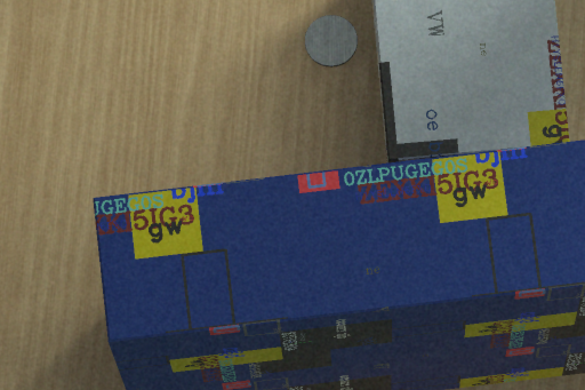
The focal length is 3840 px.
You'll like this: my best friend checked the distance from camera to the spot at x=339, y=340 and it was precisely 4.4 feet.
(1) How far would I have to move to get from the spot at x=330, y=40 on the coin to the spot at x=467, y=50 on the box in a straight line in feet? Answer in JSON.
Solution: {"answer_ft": 0.2}
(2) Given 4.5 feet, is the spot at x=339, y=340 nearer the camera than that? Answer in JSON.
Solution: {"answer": true}
